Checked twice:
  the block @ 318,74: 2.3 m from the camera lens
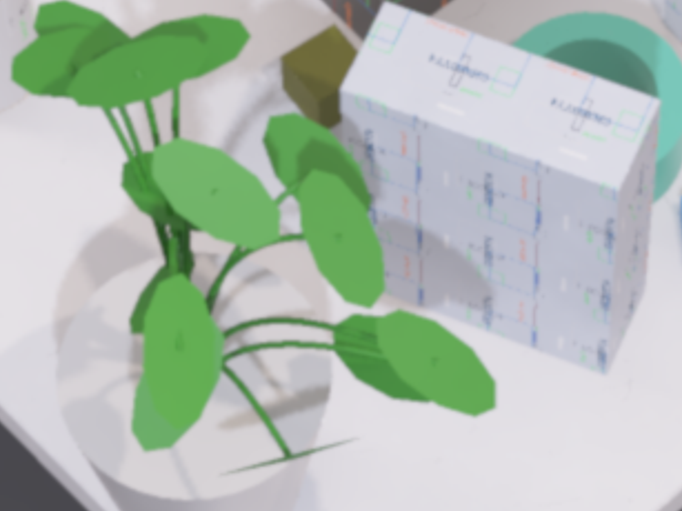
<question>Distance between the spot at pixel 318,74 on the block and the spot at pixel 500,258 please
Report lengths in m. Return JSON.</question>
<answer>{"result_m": 0.19}</answer>
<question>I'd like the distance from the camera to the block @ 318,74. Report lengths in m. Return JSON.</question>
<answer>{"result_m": 2.3}</answer>
